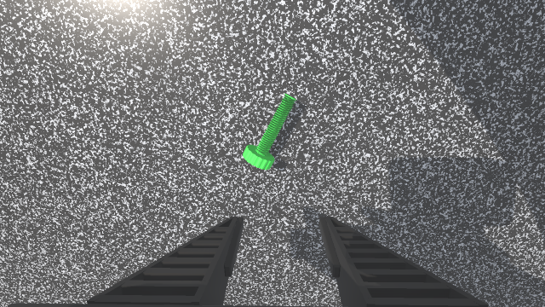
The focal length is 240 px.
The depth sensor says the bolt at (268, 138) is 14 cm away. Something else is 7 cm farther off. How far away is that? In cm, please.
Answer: 21 cm
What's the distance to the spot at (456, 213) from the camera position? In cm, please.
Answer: about 16.8 cm
